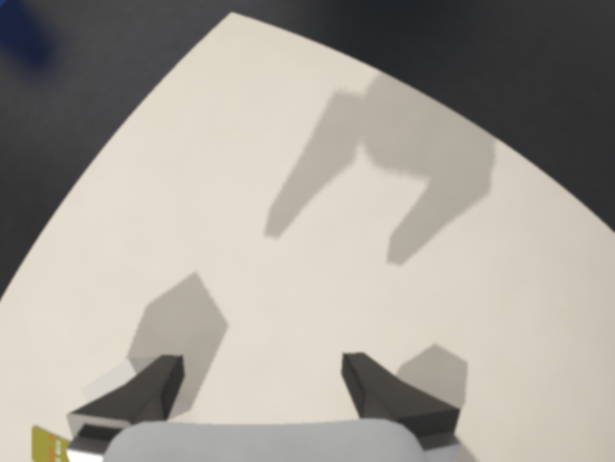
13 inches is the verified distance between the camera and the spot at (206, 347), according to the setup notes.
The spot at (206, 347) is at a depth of 13 inches.
